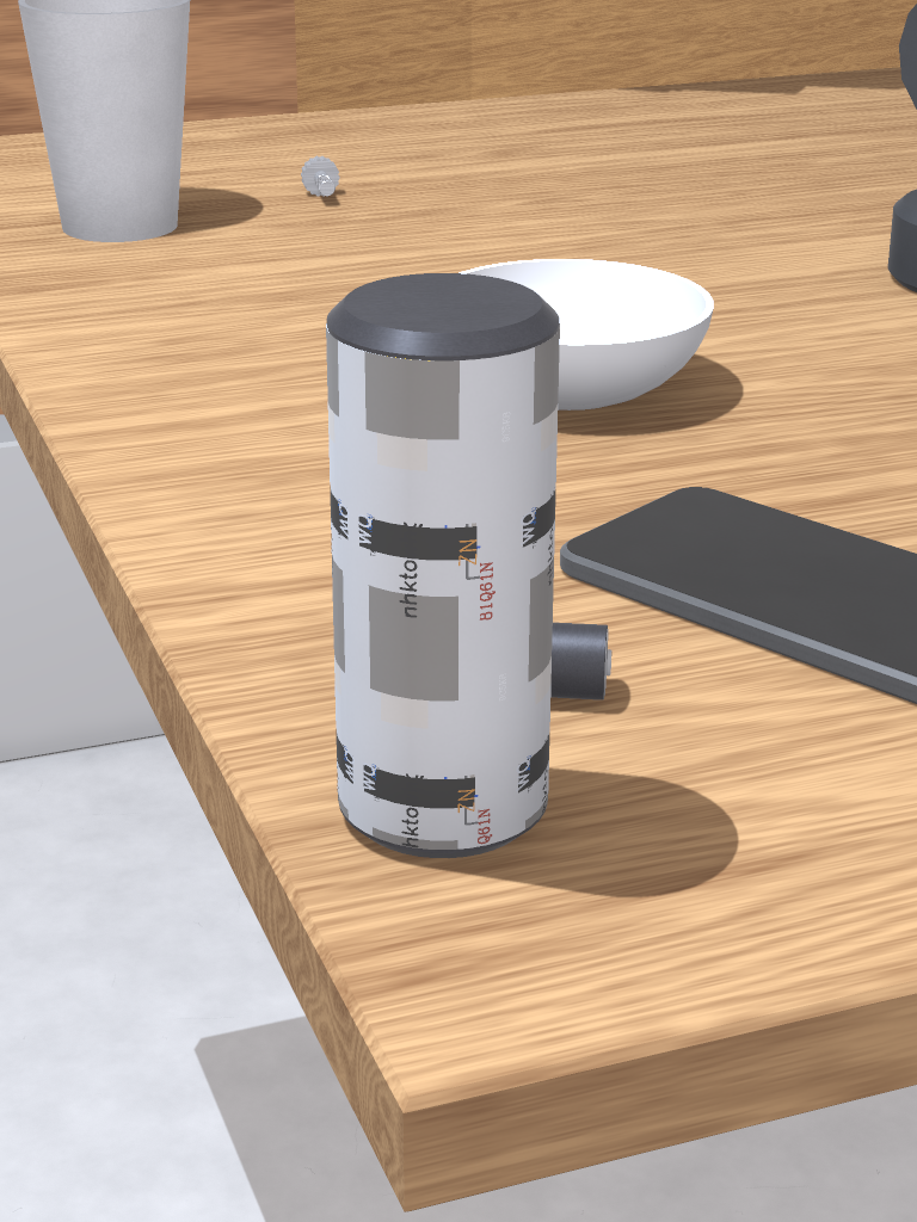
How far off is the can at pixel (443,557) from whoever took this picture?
The can at pixel (443,557) has a depth from the camera of 47.8 centimetres.
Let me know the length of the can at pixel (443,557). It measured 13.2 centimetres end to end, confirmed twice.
The span of the can at pixel (443,557) along its longest direction is 13.2 centimetres.
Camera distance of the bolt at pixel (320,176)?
The bolt at pixel (320,176) has a depth from the camera of 101.4 centimetres.
